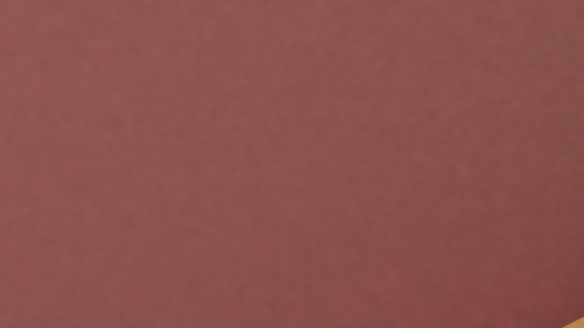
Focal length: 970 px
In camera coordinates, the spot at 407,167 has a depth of 6.1 inches.
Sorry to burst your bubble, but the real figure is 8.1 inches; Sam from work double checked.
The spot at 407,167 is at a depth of 8.1 inches.
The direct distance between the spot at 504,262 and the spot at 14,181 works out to 5.1 inches.
